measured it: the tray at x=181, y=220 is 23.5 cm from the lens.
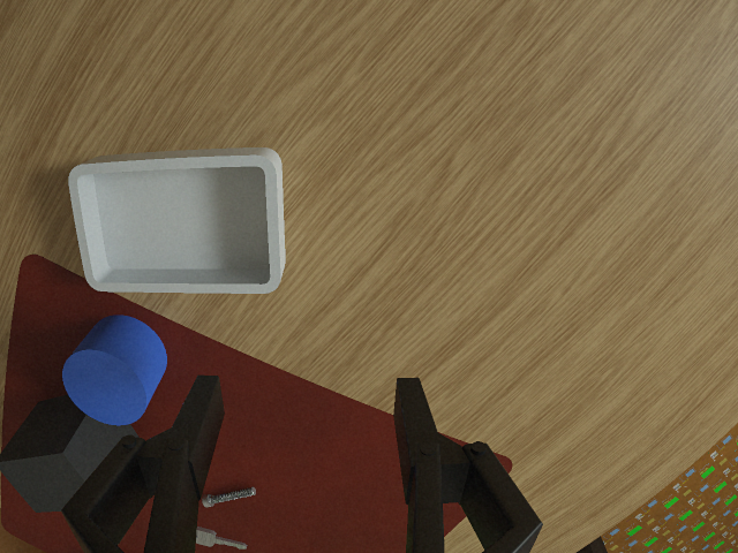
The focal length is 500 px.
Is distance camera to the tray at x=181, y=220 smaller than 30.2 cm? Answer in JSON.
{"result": true}
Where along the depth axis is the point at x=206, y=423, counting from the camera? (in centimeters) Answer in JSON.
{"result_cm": 14.9}
